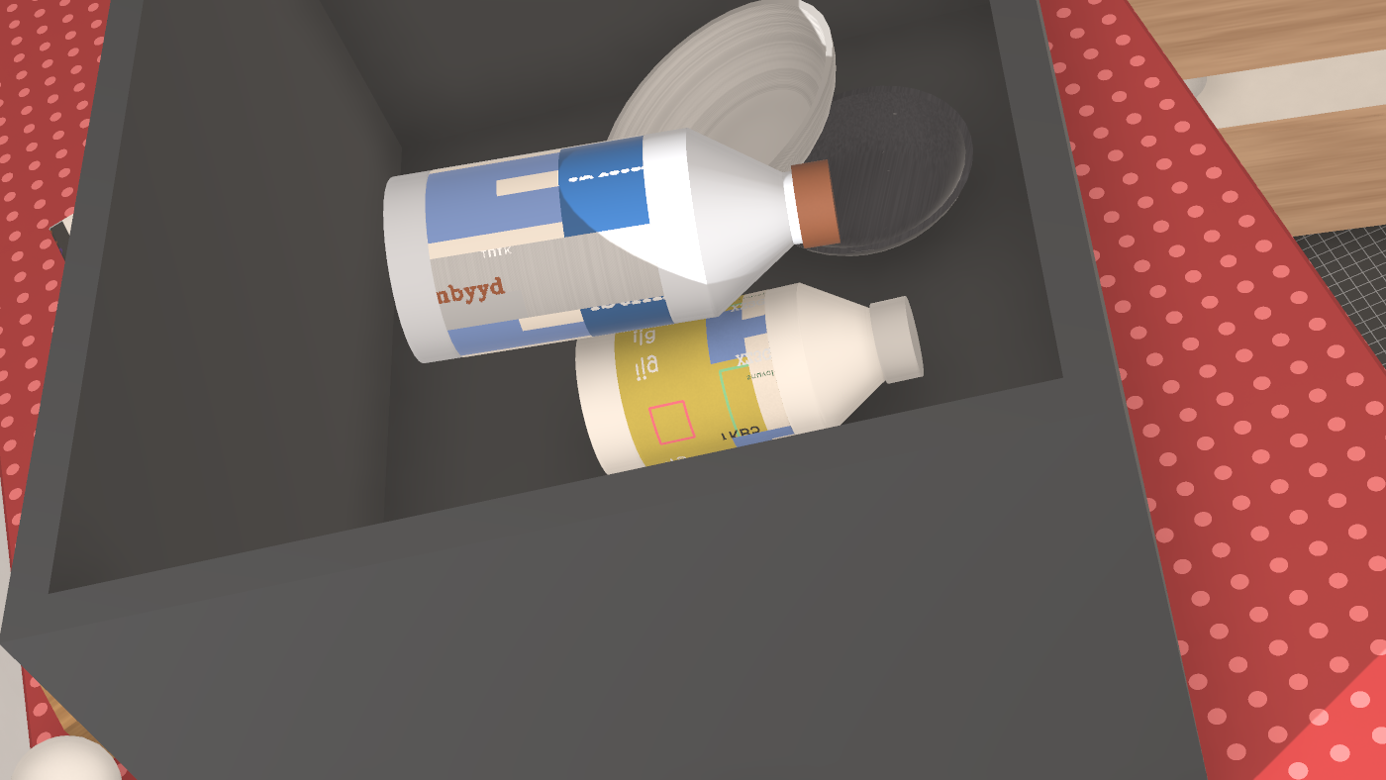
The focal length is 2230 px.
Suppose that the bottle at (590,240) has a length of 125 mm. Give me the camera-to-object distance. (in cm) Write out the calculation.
Real size = 12.5 cm (from the question)
Opposite edges: (389, 272), (833, 201)
Size in the image = sqrt((833 - 389)^2 + (272 - 201)^2) = 450 px
Distance = focal length * real size / size in the image = 2230 * 12.5 / 450 = 61.9 cm
